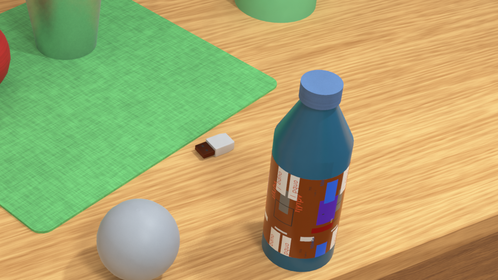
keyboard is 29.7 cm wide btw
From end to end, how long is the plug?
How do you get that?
Depth ≈ 81.5 cm
Edge pixels: (198, 152), (232, 139)
Size in pixels = √((232 - 198)² + (152 - 139)²) = 36 px
Focal length ≈ 920 px
Actual size = depth × size in pixels / focal length = 81.5 × 36 / 920 = 3.2 cm
